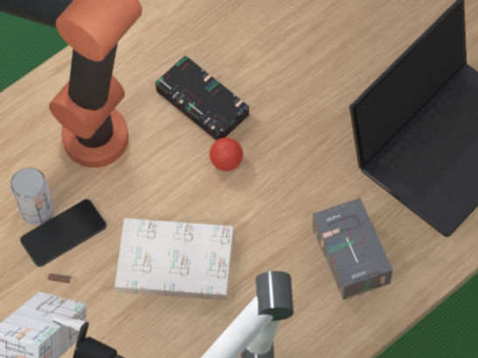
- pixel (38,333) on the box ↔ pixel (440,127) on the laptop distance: 1m
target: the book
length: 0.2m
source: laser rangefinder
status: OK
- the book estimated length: 0.2m
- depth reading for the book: 2.6m
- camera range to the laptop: 2.7m
